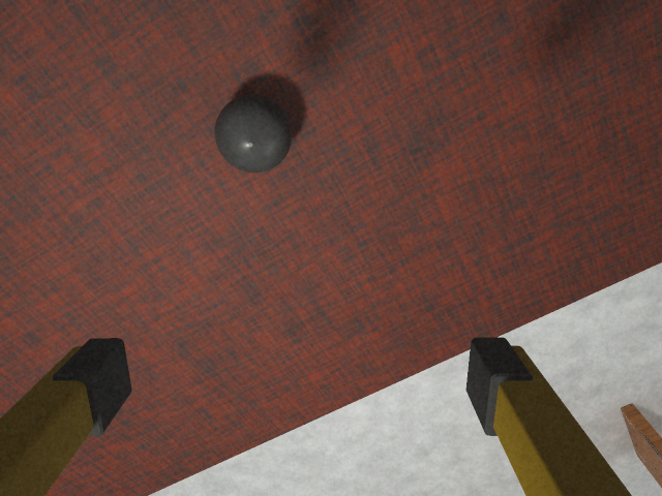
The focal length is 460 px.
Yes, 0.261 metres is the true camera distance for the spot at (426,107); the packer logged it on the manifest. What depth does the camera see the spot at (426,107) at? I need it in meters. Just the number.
0.261

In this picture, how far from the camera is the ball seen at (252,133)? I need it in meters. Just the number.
0.222

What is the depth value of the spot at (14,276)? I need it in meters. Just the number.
0.293

